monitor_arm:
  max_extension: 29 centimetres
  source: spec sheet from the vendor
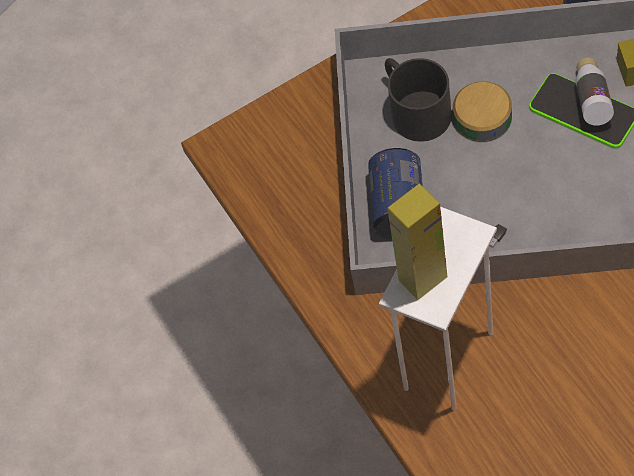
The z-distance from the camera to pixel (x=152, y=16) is 346 centimetres.
